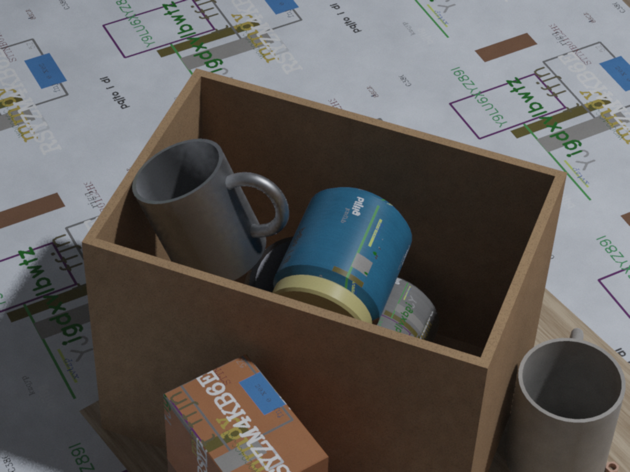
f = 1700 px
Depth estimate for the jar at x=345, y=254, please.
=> Its depth is about 48.1 inches.
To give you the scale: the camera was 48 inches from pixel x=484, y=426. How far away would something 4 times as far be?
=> It works out to 192 inches.
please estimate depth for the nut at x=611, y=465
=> 53.1 inches.
